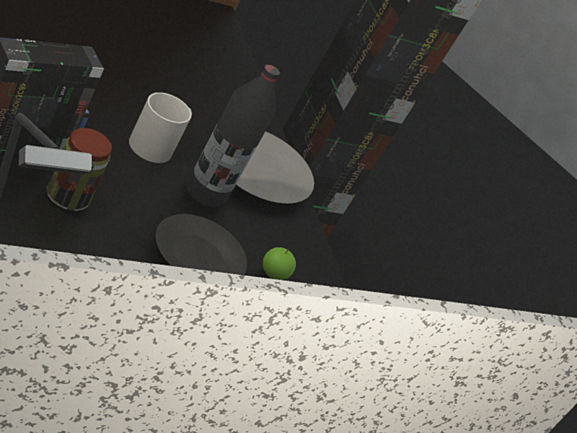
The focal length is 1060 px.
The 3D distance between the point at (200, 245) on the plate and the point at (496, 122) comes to 3.352 meters.
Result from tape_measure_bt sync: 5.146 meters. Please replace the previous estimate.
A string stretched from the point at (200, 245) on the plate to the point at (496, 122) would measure 5.146 meters.
